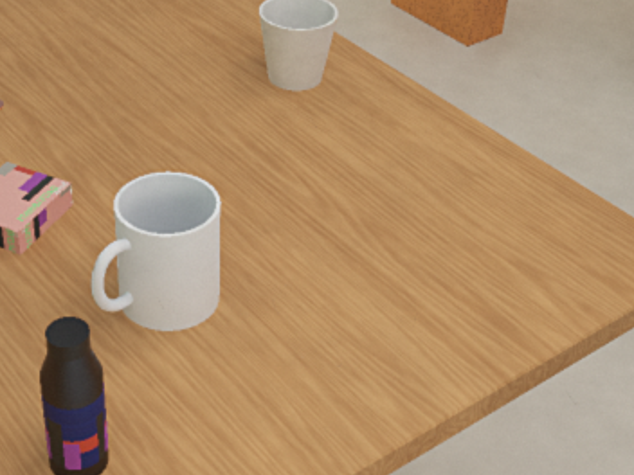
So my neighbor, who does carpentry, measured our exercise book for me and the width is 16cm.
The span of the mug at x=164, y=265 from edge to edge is 10cm.
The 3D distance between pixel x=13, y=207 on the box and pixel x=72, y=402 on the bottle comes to 31cm.
